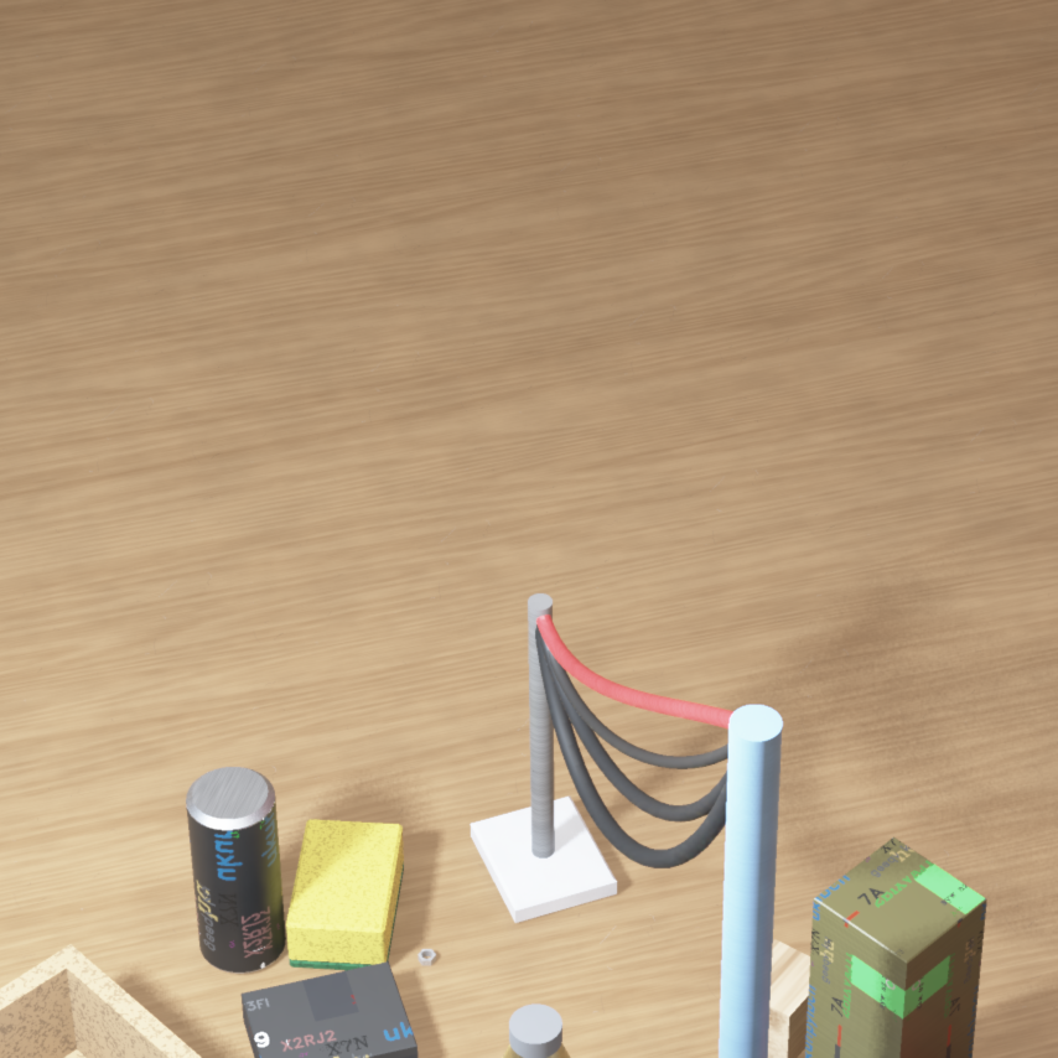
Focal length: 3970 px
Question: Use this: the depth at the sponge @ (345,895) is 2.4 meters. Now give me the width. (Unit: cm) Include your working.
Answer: Depth = 240.0 cm (your figure)
Edges: (294, 886), (396, 904)
Size in the image = sqrt((396 - 294)^2 + (904 - 886)^2) = 104 px
Actual size = depth * size in the image / focal length = 240.0 * 104 / 3970 = 6.3 cm
